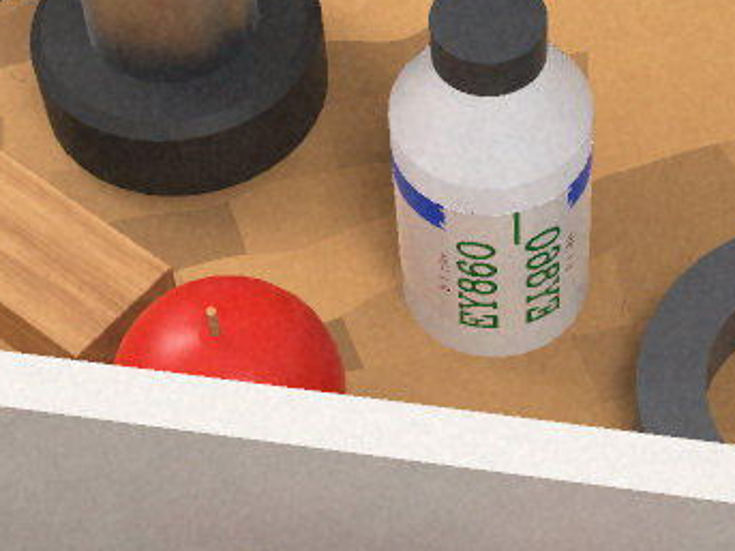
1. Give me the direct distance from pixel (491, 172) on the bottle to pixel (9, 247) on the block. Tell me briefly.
roughly 6 in
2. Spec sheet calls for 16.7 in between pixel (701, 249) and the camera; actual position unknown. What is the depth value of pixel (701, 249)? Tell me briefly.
Roughly 25.4 in from the viewpoint.
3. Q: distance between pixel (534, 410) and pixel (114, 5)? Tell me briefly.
Roughly 6.5 in in a straight line.
